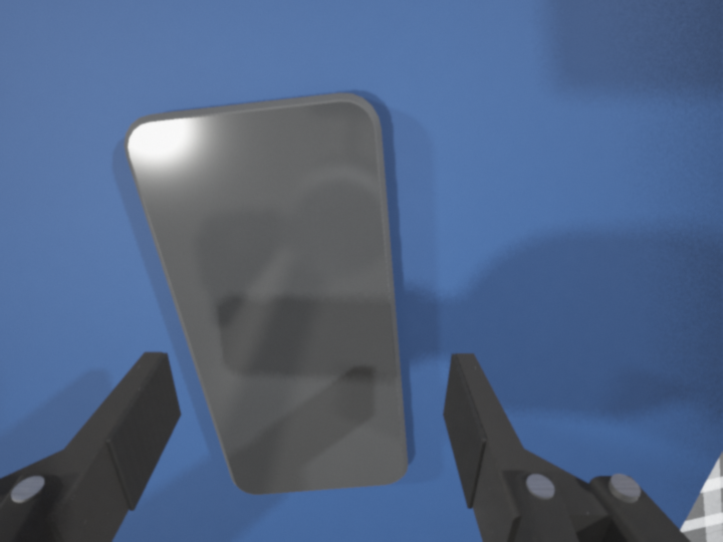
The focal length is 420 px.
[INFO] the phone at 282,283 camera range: 0.127 metres.
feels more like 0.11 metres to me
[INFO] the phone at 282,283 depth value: 0.127 metres.
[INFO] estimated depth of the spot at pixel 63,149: 0.119 metres.
